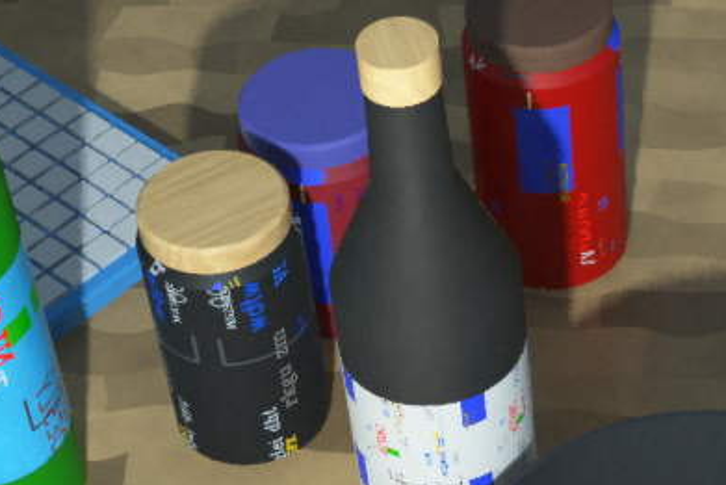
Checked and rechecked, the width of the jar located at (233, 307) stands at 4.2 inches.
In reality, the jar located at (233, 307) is 4.2 inches wide.
